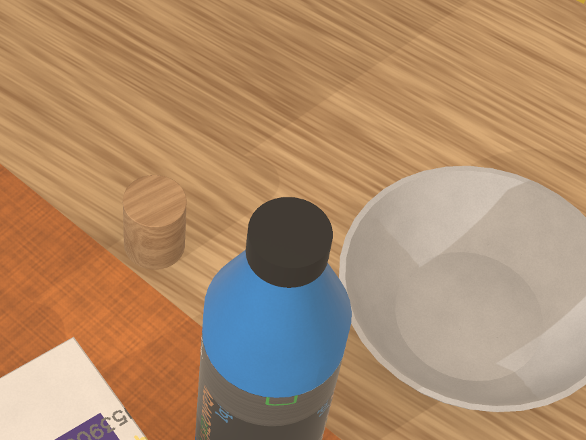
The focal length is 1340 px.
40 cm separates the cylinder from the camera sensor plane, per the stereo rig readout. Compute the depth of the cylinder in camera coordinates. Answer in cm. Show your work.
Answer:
Distance from the camera = 40.0 cm (from the question)
Answer: 40.0 cm
